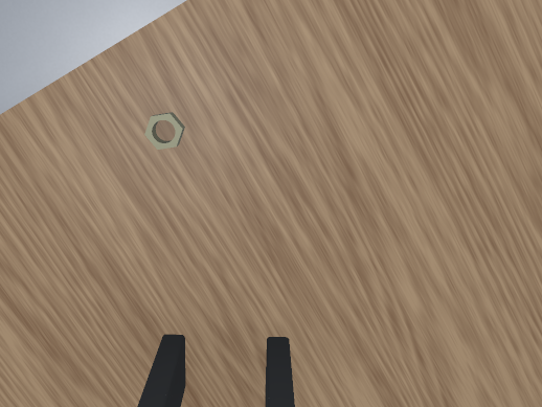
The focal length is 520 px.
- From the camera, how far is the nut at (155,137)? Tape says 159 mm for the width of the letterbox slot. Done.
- Approx. 149 mm
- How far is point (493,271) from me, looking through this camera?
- Approx. 164 mm
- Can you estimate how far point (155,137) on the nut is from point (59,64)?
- Approx. 35 mm
